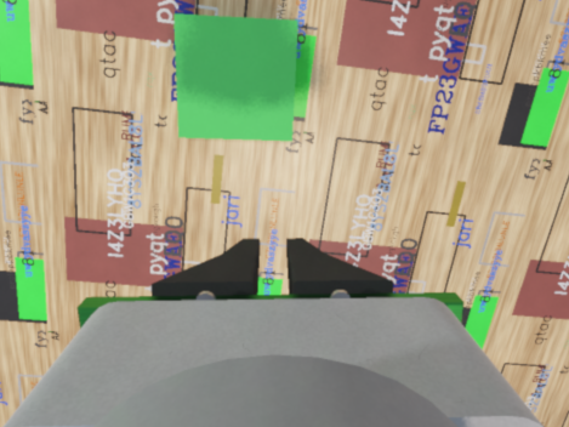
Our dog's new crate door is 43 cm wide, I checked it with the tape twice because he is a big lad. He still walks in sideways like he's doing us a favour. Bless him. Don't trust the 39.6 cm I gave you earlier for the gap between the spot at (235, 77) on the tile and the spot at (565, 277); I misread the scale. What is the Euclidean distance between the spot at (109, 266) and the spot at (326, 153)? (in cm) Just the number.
23.1
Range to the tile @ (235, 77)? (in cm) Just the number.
30.5
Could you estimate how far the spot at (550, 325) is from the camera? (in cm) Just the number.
42.2
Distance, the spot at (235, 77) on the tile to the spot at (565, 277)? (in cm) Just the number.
38.5
